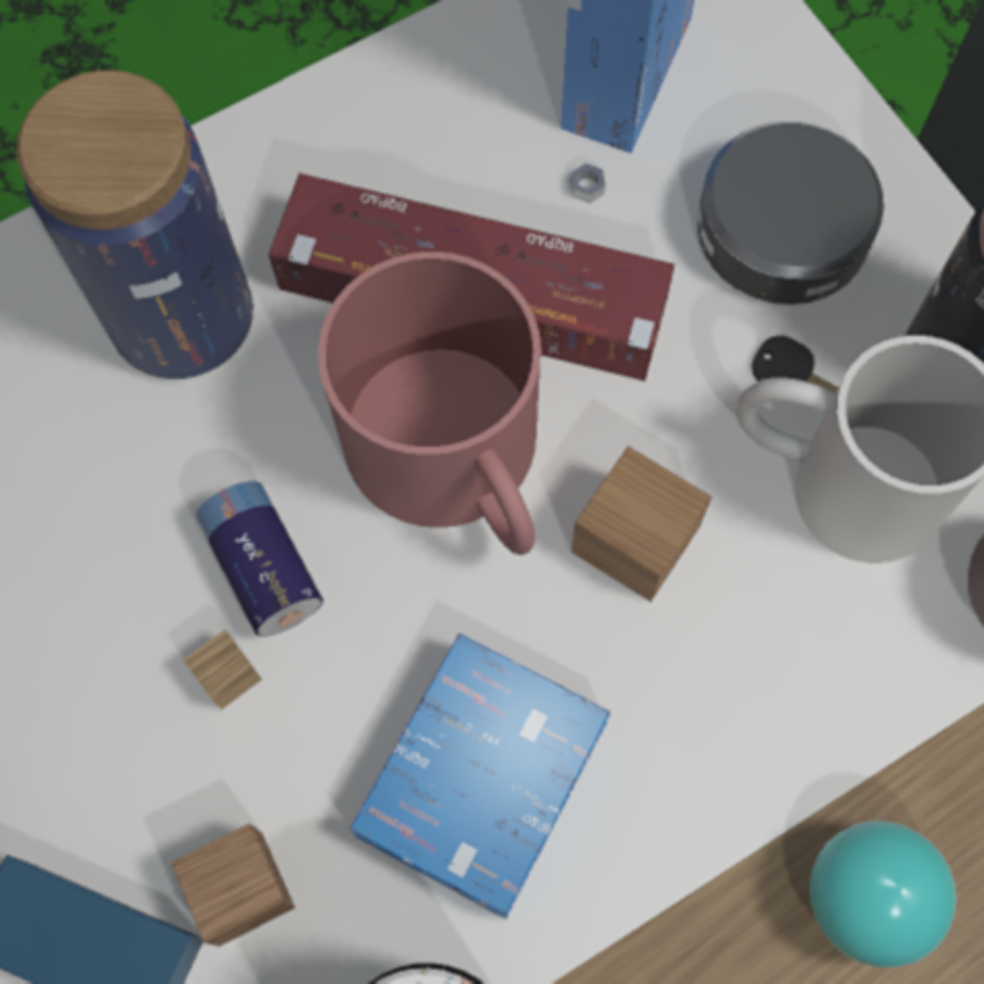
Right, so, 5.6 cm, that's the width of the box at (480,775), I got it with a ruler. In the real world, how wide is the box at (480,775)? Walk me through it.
Physical size = 5.6 cm (your figure)
So the width is 5.6 cm.
